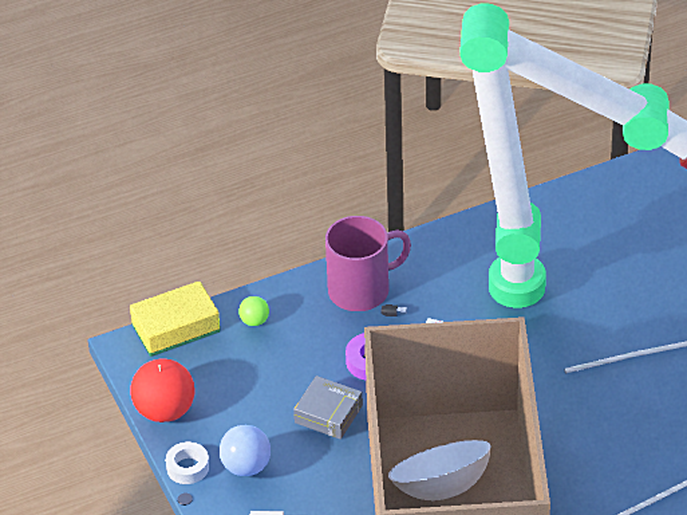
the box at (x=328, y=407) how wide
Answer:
0.07m.
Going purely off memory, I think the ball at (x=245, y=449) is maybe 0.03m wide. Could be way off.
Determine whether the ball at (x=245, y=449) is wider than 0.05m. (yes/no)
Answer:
Yes.
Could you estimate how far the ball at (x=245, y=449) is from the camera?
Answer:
3.39m.
